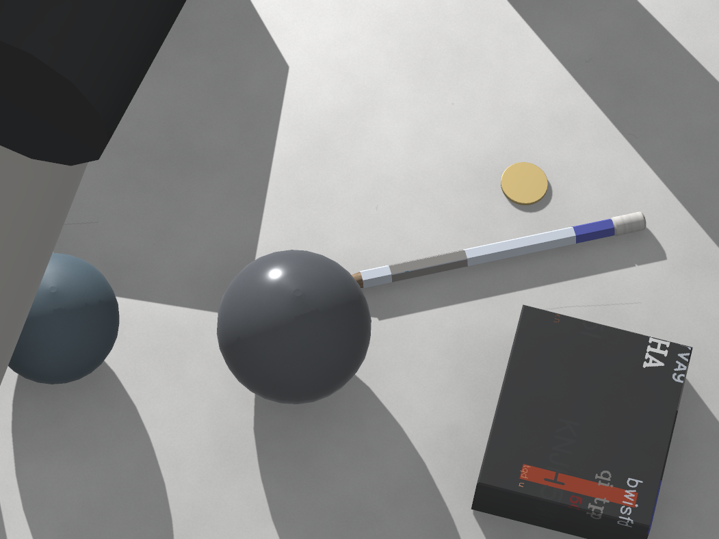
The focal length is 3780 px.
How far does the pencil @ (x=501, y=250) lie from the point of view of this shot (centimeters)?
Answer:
about 168.2 cm
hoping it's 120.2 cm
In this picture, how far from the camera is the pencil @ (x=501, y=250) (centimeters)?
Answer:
about 168.2 cm
